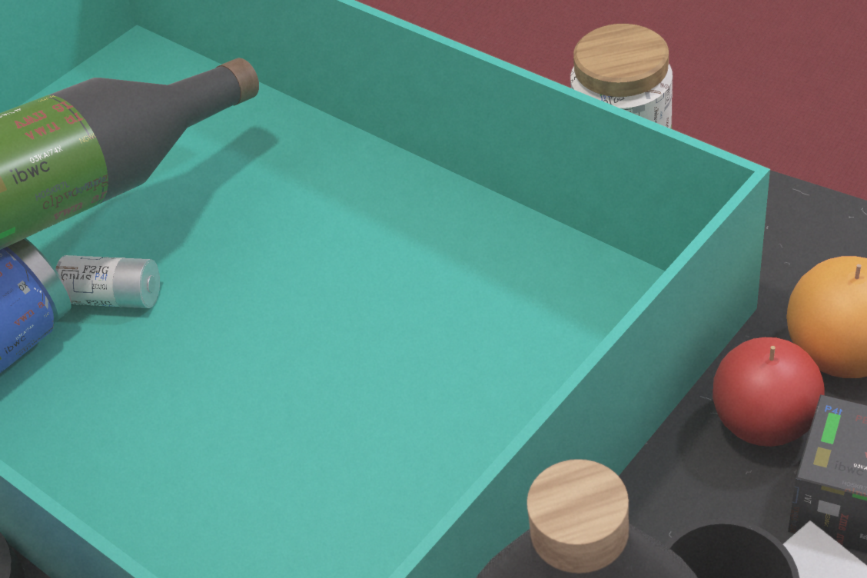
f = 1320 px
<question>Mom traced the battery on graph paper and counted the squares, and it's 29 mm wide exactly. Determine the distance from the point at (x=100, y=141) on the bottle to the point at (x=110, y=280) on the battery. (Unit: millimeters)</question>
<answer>89</answer>
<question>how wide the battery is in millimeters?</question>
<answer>29</answer>
